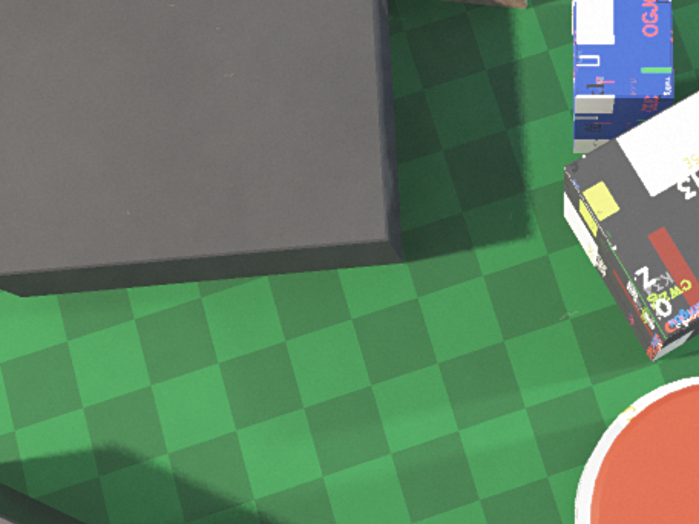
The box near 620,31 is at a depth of 0.433 m.
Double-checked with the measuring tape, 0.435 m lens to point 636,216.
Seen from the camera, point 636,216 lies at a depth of 0.435 m.
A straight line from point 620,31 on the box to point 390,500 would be 0.192 m long.
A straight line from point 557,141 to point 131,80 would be 0.162 m long.
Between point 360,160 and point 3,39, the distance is 0.14 m.
